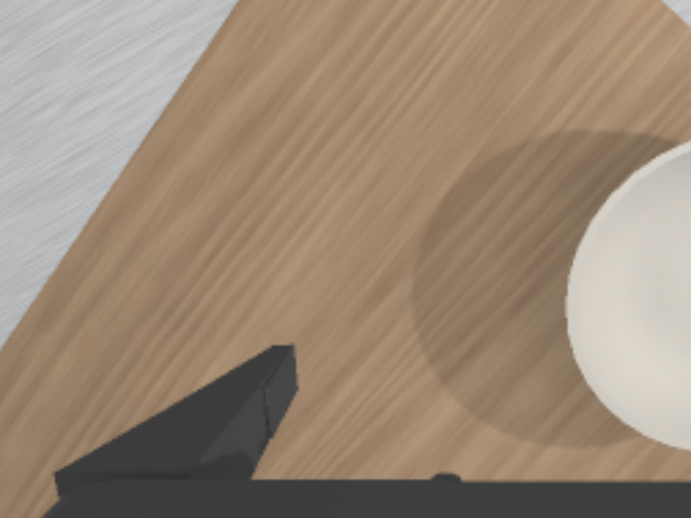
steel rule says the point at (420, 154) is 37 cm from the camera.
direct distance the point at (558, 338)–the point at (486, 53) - 14.8 cm
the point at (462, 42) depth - 35.1 cm
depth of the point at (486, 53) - 35 cm
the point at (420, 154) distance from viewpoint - 37 cm
